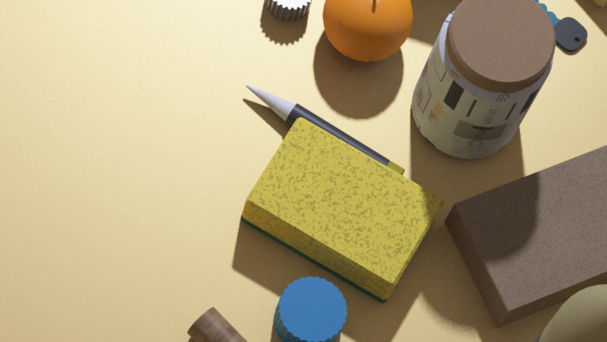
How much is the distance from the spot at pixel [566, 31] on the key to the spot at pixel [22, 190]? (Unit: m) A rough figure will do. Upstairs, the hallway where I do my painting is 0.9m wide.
0.4m
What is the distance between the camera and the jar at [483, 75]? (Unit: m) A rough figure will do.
1.5m
